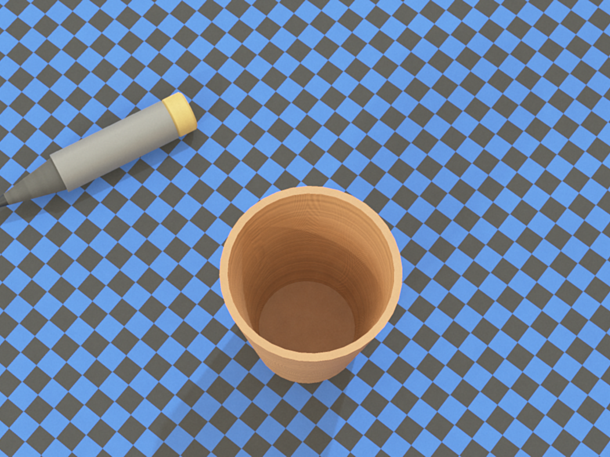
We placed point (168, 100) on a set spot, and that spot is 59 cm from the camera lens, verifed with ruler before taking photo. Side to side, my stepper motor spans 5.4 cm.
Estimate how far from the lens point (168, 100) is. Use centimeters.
59 centimetres.

